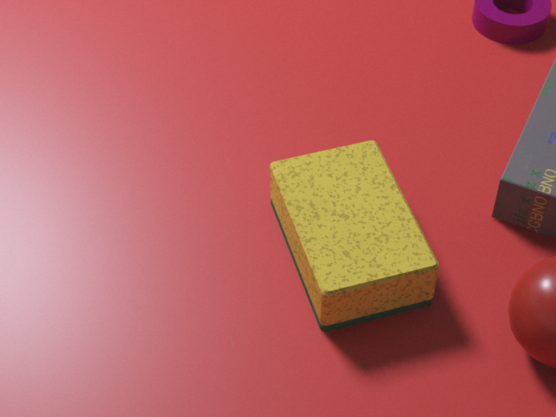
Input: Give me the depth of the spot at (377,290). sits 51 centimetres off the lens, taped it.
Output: 51 centimetres
